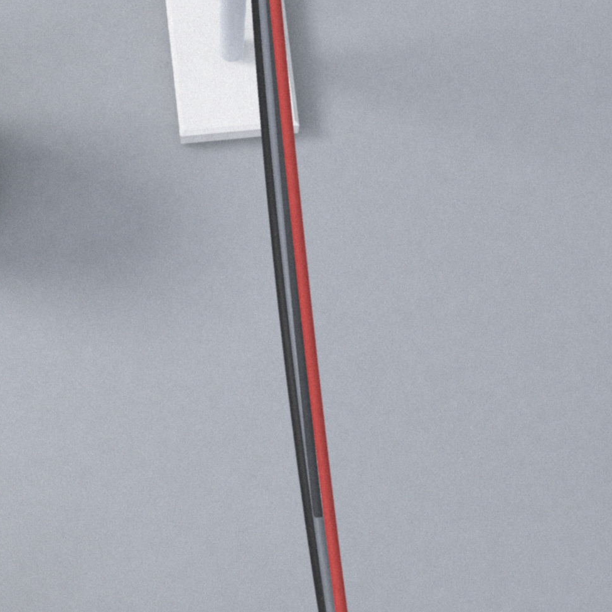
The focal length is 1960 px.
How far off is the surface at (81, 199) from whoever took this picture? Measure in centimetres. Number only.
92
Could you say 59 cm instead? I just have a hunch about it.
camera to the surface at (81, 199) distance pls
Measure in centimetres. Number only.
92
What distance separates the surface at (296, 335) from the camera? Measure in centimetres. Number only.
67
